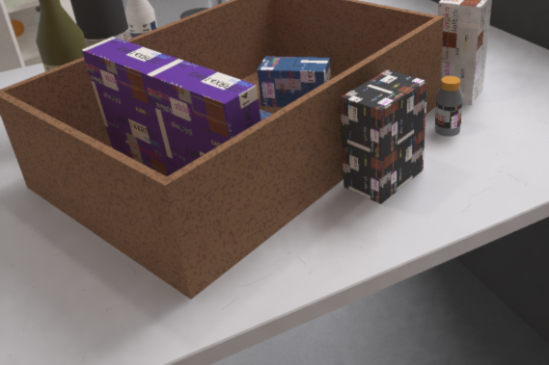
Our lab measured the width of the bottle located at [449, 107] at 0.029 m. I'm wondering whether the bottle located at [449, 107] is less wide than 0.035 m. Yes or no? yes
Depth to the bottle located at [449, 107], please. 0.701 m
